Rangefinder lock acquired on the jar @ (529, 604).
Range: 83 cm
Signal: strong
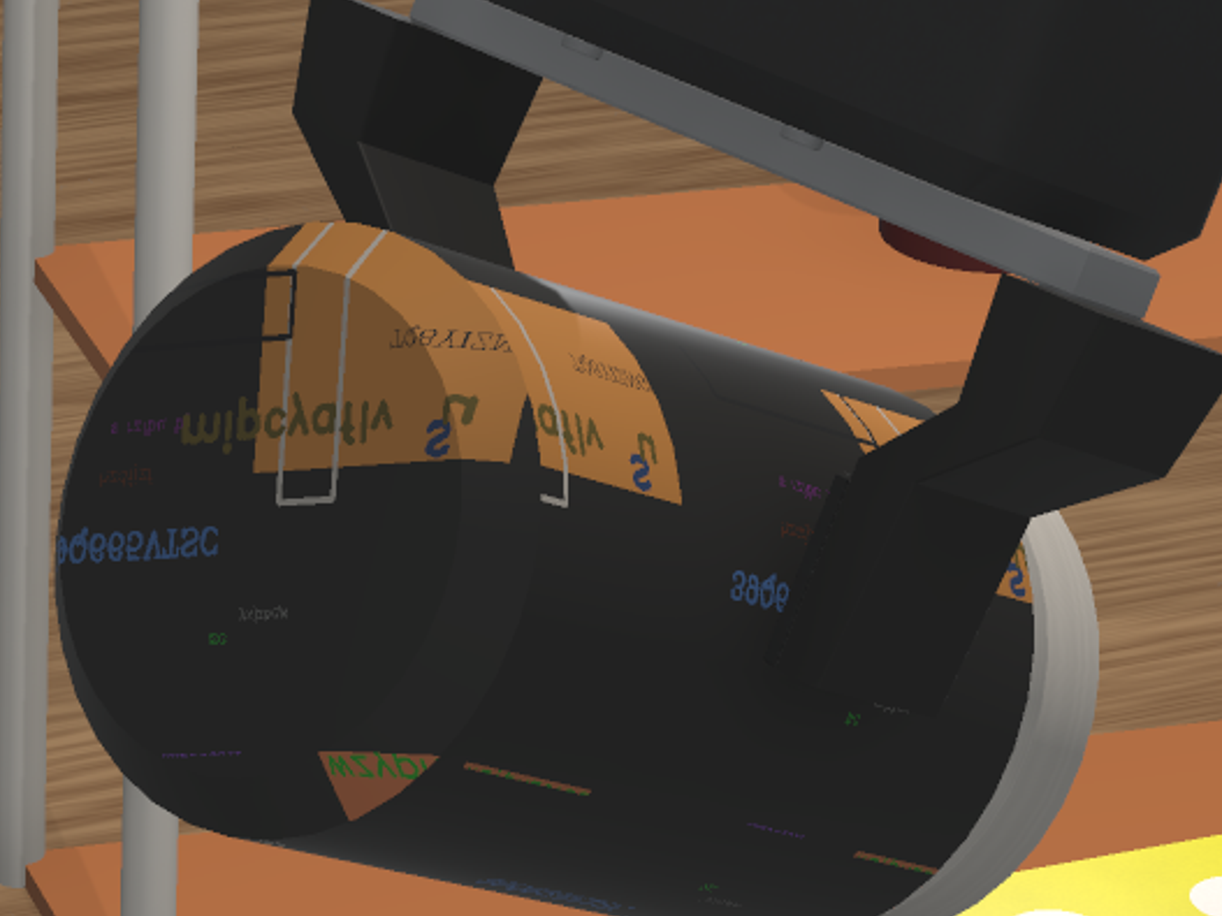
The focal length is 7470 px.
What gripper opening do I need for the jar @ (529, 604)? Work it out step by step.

Distance = 83.0 cm (as stated)
Edges: (498, 892), (658, 315)
Apparent span = √((658 - 498)² + (892 - 315)²) = 599 px
Real span = distance × apparent span / focal length = 83.0 × 599 / 7470 = 6.7 cm
